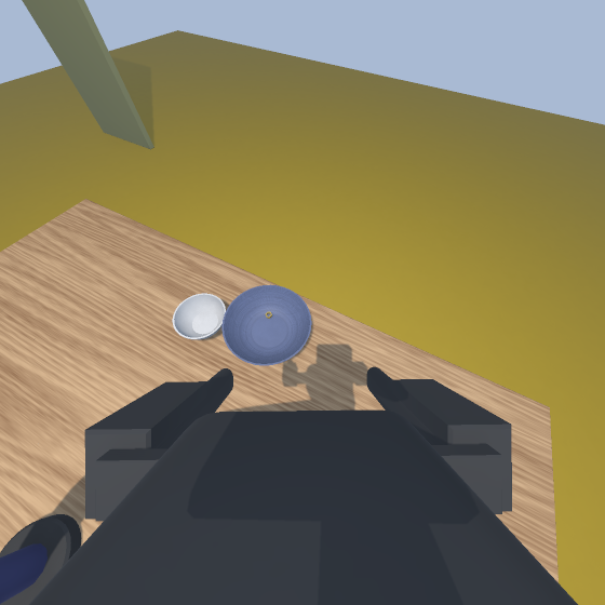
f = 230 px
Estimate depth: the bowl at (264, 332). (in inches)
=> The bowl at (264, 332) sits about 18.6 inches away.
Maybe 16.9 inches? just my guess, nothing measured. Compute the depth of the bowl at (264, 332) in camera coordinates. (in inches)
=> Roughly 18.6 inches from the viewpoint.
